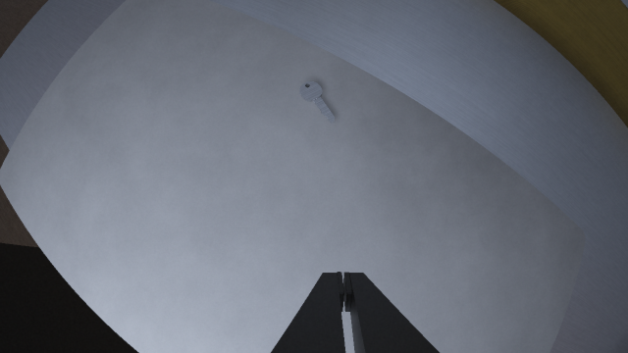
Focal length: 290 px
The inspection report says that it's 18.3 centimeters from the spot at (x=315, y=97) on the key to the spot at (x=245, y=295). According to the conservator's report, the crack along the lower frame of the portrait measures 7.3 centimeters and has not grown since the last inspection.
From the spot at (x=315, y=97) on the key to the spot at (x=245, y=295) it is 18.3 centimeters.
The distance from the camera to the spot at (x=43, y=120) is 23.7 centimeters.
